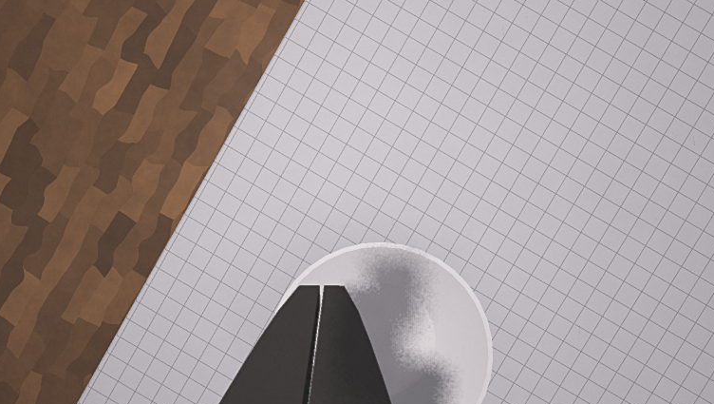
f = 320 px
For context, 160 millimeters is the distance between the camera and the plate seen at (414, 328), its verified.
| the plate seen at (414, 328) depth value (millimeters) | 160 |
